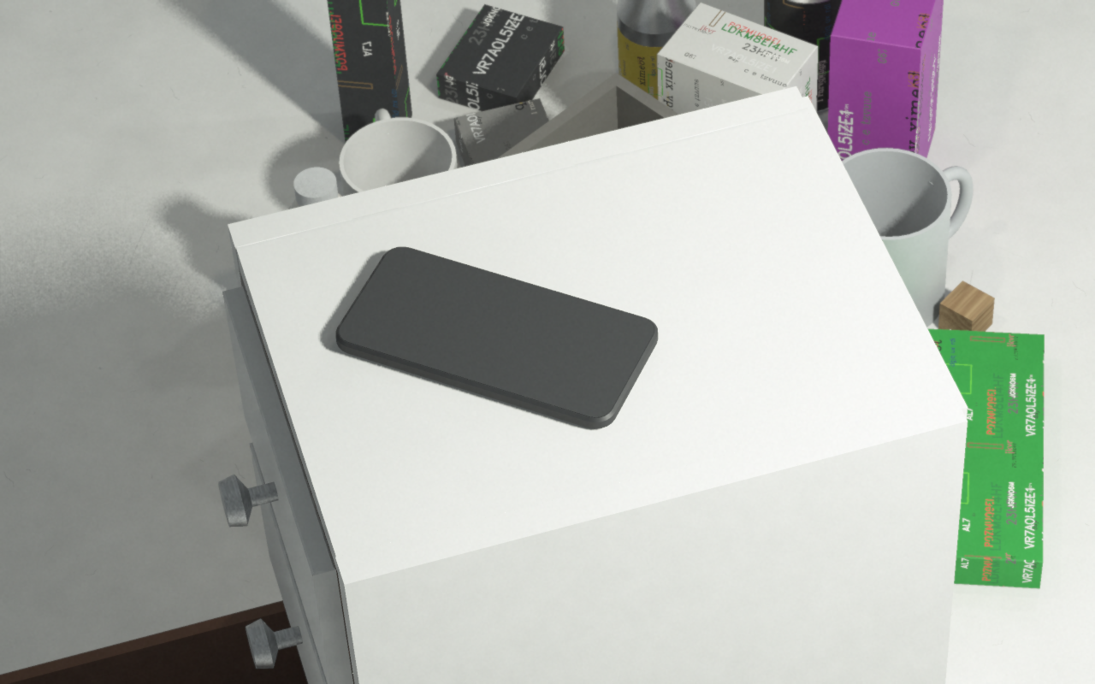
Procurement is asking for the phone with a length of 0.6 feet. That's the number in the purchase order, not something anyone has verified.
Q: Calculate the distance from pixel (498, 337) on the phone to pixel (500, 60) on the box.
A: 2.9 feet
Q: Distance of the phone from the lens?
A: 5.3 feet
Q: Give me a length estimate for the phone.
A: 0.5 feet
